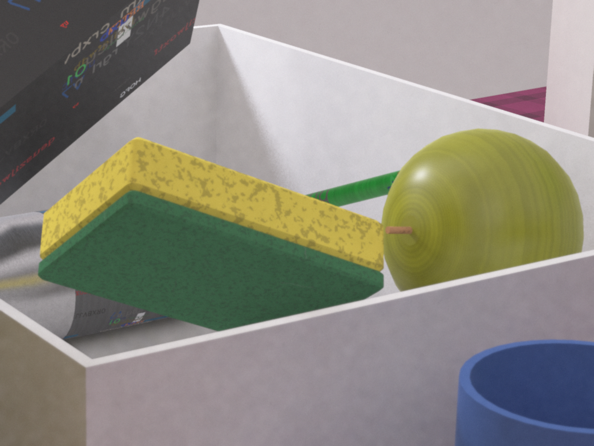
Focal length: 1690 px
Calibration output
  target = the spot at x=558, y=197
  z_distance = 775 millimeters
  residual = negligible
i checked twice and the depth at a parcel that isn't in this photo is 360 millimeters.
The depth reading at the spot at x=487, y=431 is 603 millimeters.
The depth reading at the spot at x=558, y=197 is 775 millimeters.
